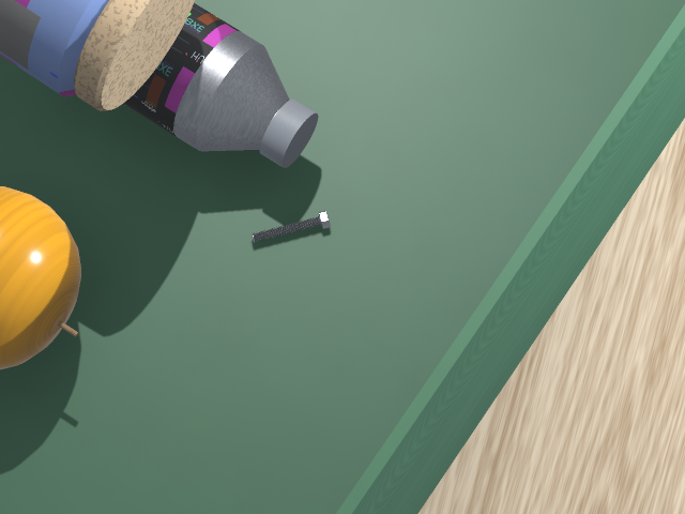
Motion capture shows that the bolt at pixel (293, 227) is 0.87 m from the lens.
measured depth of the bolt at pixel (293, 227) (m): 0.87
